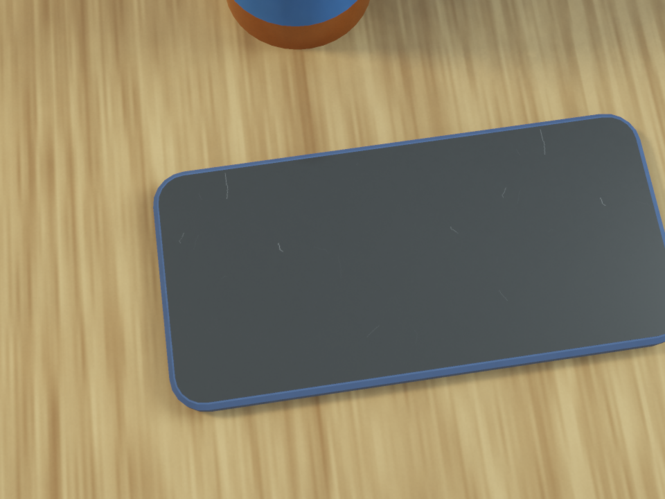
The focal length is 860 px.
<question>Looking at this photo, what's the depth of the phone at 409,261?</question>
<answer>10.2 in.</answer>
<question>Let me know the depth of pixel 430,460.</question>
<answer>9.8 in.</answer>
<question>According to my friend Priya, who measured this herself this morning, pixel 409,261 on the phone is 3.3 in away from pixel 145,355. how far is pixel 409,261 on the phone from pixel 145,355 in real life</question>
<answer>3.3 in.</answer>
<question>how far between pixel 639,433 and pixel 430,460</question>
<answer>2.4 in.</answer>
